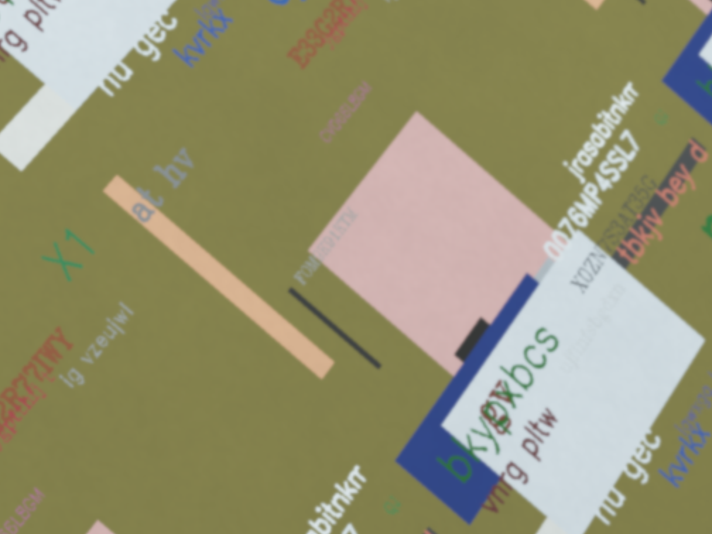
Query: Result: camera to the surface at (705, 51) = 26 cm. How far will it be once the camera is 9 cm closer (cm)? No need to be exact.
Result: 17 cm.
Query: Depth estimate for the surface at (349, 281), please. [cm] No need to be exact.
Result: Approximately 23 cm.
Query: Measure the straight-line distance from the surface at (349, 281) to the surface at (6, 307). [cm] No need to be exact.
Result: Approximately 3 cm.
